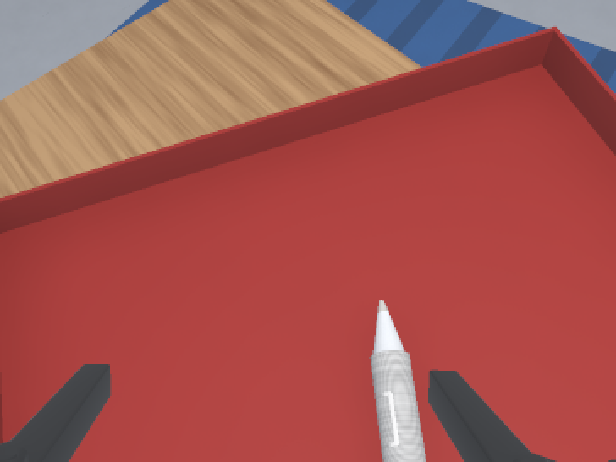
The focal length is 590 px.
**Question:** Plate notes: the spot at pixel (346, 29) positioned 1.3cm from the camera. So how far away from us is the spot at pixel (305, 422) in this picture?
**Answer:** about 25cm

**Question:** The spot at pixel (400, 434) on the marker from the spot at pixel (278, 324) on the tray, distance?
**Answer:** about 7cm

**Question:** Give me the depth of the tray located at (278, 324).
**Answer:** about 27cm

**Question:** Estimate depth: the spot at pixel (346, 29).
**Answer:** That 1.3cm doesn't fit this picture. I'd estimate 36cm.

